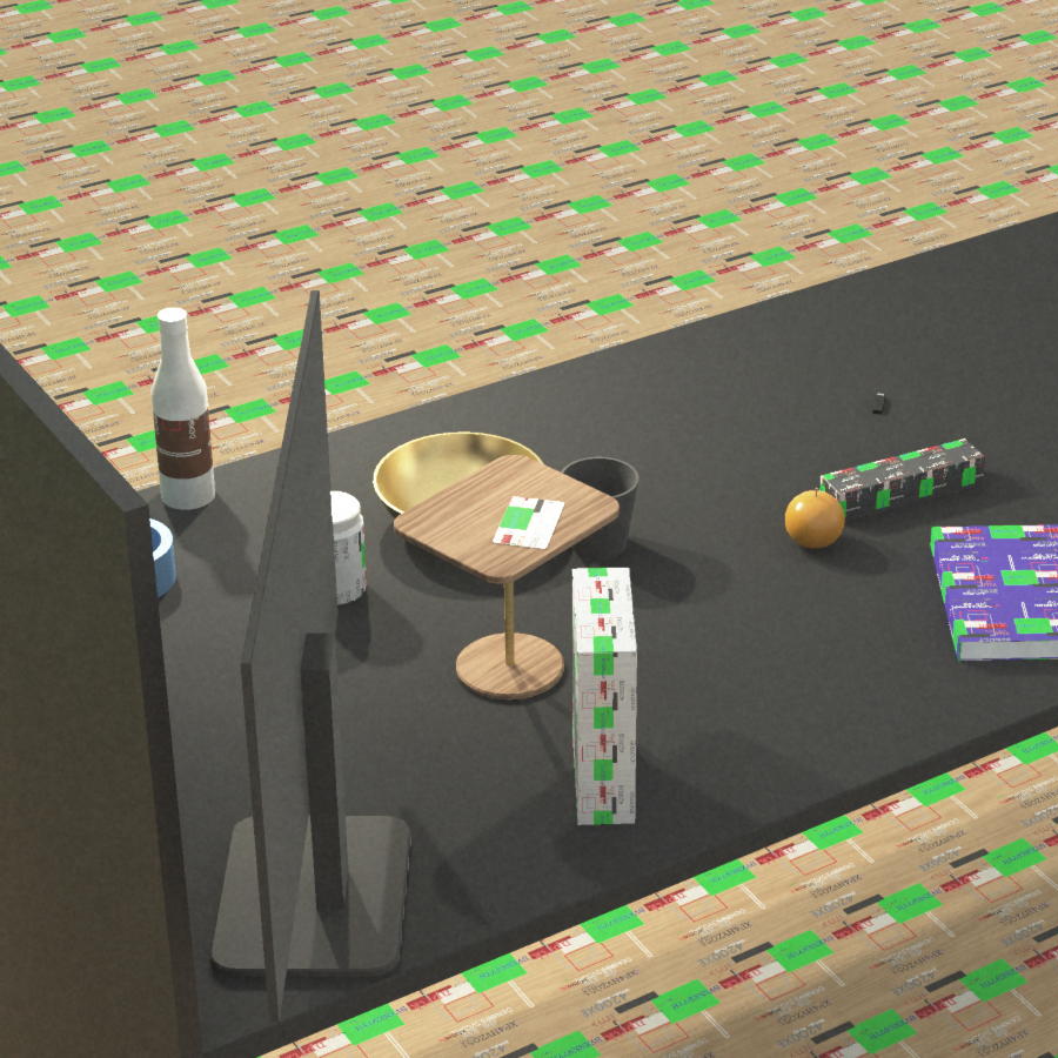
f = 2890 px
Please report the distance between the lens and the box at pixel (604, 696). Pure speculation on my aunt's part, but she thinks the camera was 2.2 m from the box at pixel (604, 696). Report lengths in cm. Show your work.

Actual size ≈ 24.4 cm
Endpoints: (604, 568), (604, 823)
Size in pixels = 823 - 568 = 255 px
Depth = focal length * actual size / size in pixels = 2890 * 24.4 / 255 = 276.5 cm
